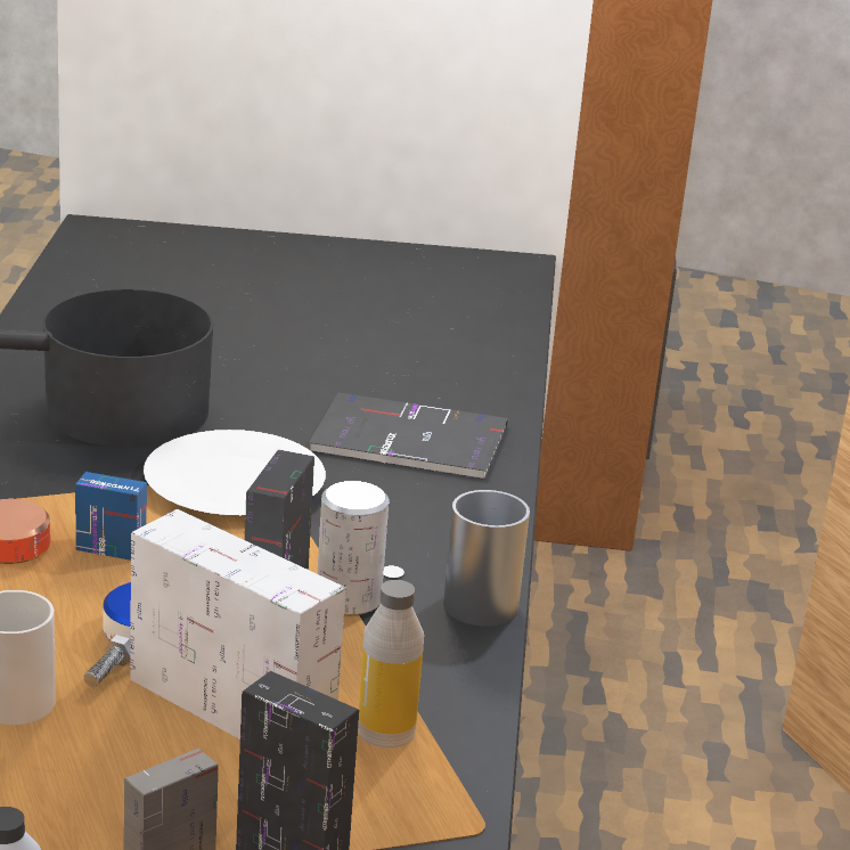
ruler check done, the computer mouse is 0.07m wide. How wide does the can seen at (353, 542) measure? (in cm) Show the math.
Distance: about 198.2 cm
Opposite edges: (319, 546), (384, 550)
Apparent size = sqrt((384 - 319)^2 + (550 - 546)^2) = 65 px
Focal length: about 2020 px
True size = distance * apparent size / focal length = 198.2 * 65 / 2020 = 6.4 cm
